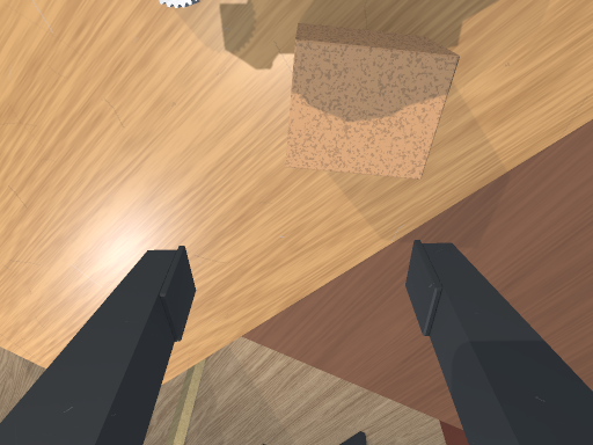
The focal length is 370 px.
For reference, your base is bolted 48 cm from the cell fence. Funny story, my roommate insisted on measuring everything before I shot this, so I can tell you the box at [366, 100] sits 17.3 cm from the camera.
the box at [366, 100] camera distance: 17.3 cm.
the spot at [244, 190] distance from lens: 27 cm.
